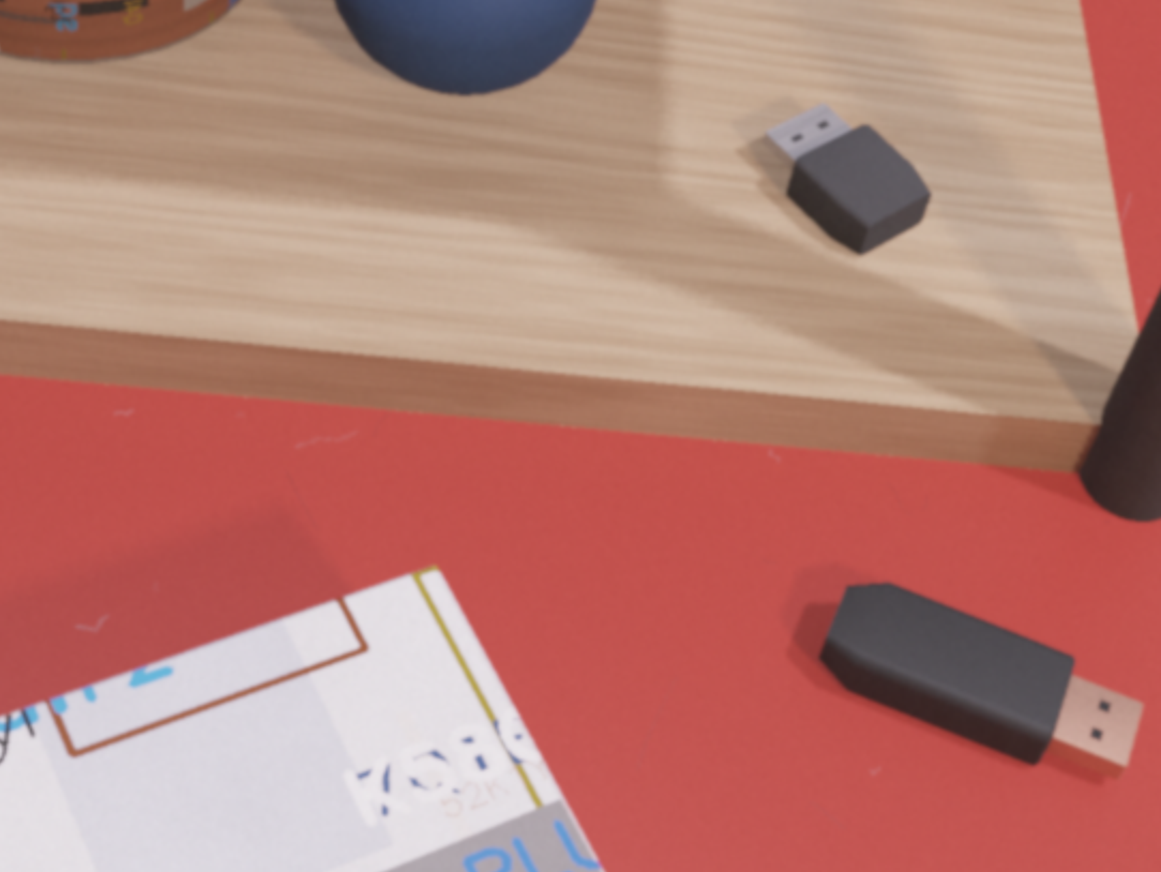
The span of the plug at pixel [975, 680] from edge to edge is 1.8 centimeters.
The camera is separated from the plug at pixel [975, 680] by 36.3 centimeters.
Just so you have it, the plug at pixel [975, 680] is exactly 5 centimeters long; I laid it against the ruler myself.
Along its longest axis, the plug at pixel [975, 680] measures 5 centimeters.
